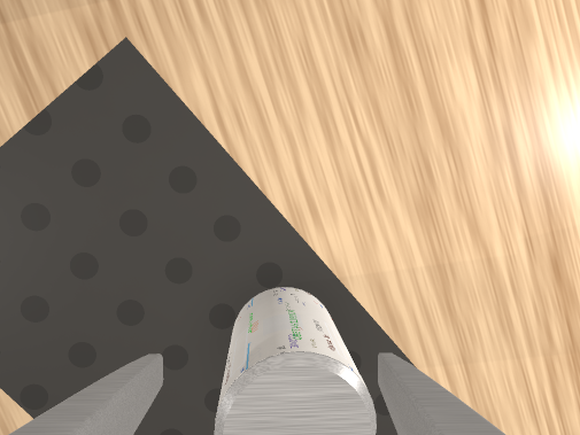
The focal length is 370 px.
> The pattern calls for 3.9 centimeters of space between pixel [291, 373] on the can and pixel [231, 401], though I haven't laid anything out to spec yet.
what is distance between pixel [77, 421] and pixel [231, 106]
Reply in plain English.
I get 20.3 centimeters.
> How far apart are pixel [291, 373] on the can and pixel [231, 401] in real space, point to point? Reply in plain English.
About 2.9 centimeters apart.
